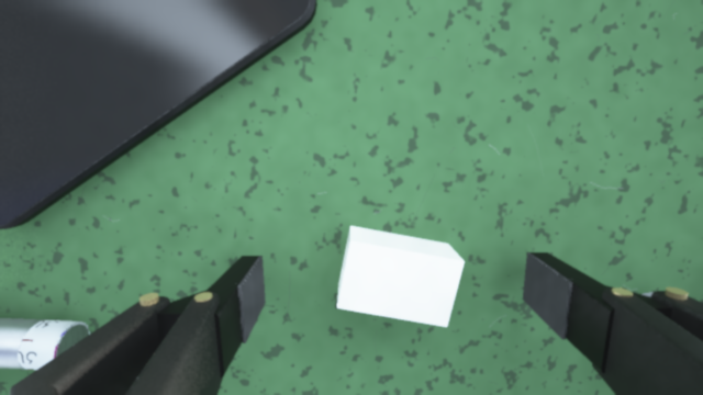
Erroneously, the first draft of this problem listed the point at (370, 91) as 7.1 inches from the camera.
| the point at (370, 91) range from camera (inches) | 5.2 |
